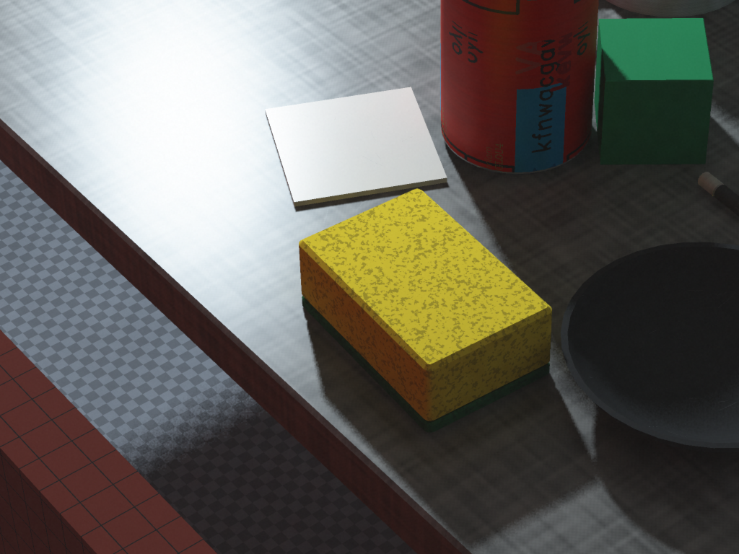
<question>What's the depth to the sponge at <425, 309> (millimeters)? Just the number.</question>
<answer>949</answer>
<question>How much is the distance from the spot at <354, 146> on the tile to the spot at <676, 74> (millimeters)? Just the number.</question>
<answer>160</answer>
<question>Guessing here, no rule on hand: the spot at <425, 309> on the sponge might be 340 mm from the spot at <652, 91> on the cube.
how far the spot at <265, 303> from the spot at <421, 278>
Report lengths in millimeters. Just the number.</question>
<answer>86</answer>
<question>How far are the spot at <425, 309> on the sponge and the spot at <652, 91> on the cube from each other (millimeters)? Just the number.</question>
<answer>181</answer>
